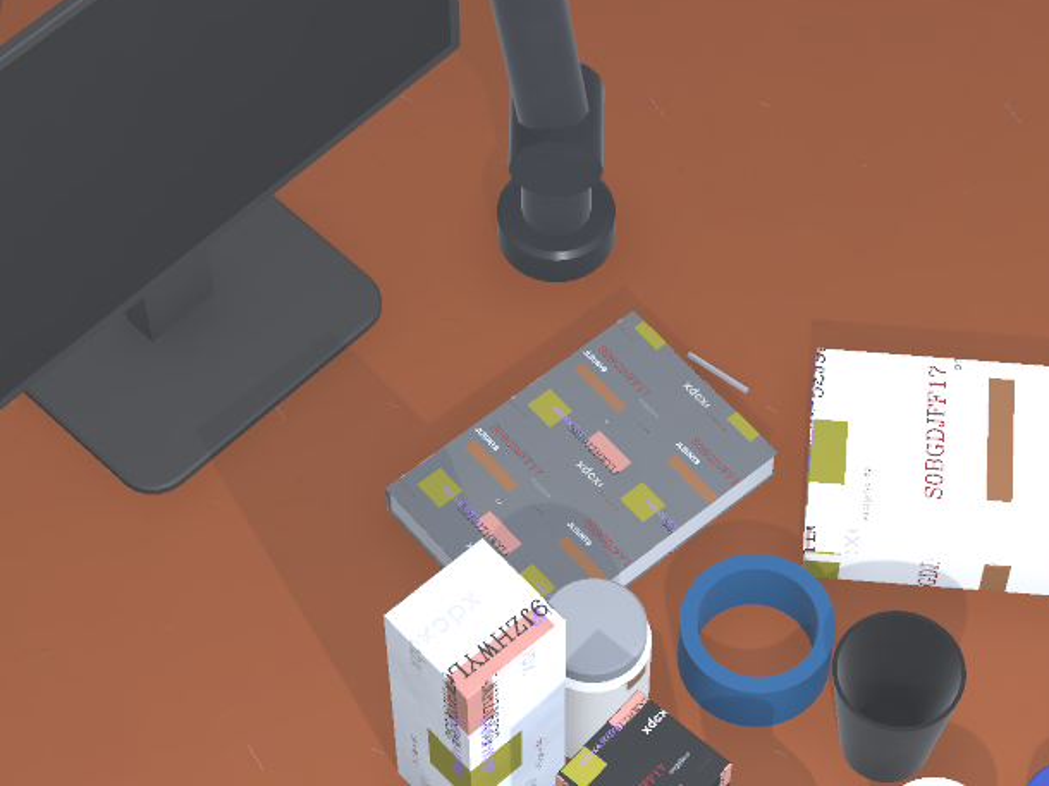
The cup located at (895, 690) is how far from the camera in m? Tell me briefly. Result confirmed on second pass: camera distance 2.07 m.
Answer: 2.07 m, as you mentioned.
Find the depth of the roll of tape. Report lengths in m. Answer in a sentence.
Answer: The depth is 2.1 m.
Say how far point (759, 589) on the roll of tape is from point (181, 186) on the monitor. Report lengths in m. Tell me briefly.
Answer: 0.44 m
